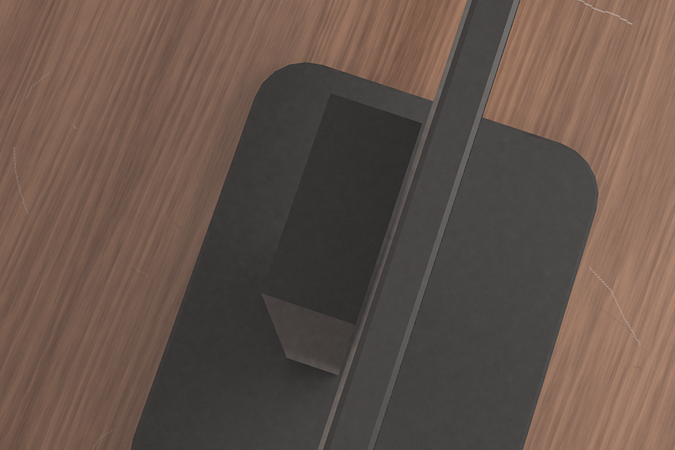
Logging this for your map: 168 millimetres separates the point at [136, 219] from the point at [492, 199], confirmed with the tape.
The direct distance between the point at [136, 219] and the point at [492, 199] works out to 168 millimetres.
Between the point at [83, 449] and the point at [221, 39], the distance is 204 millimetres.
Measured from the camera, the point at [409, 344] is 593 millimetres away.
